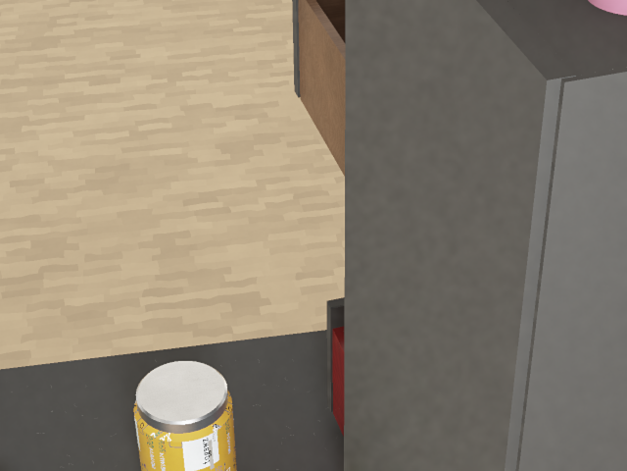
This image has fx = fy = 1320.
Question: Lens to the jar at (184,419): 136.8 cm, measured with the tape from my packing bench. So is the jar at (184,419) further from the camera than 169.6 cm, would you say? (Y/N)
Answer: N.

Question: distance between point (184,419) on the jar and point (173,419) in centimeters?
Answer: 1.1

